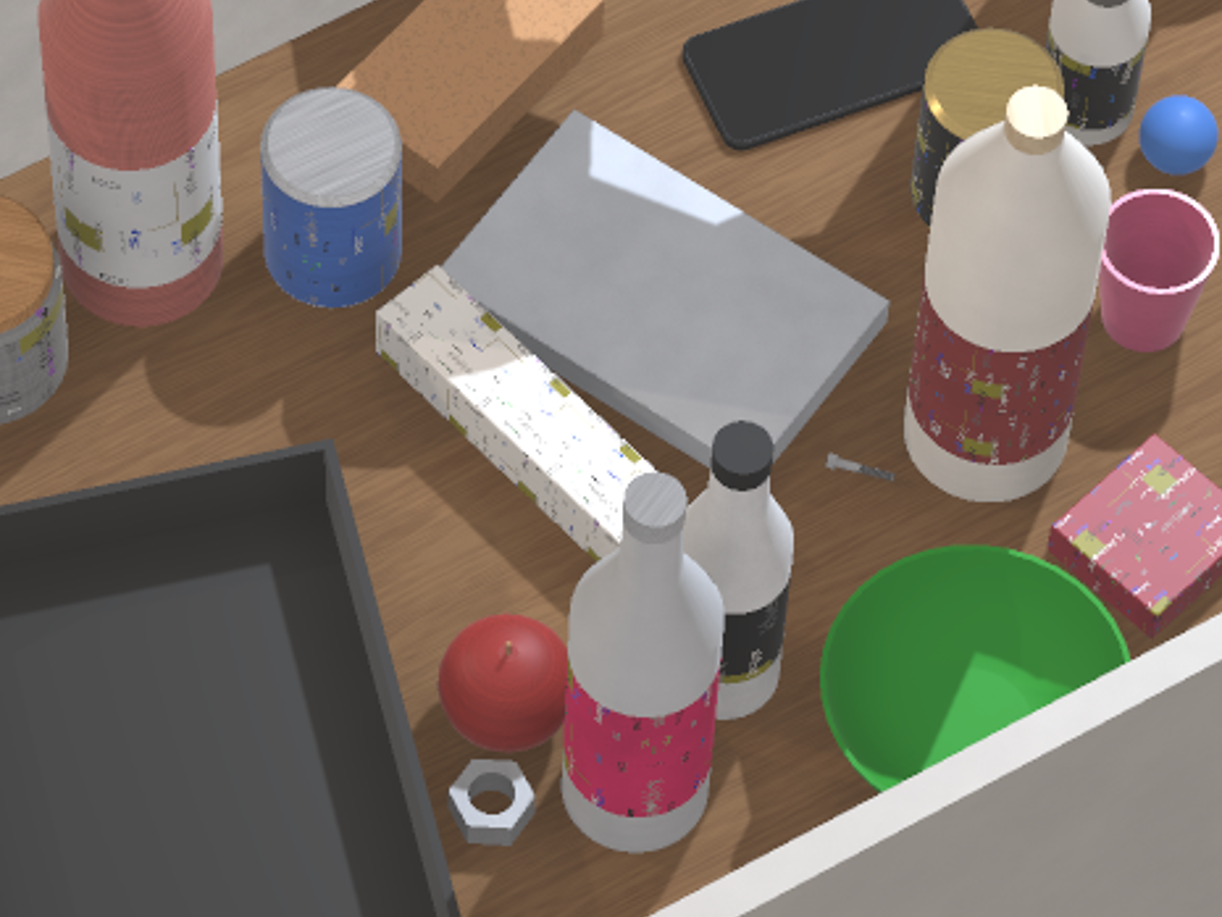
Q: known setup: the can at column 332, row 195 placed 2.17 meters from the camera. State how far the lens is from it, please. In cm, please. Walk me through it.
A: Distance = 217.0 cm (your figure)
There's nothing to calculate: the depth is 217.0 cm.
